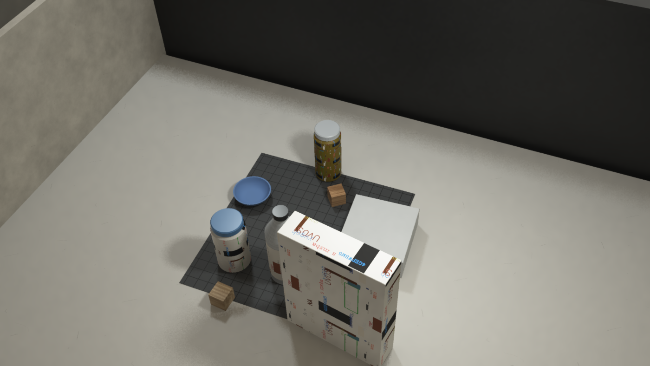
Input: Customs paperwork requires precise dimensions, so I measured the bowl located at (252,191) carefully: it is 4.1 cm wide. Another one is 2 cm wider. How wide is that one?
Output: 6.1 cm
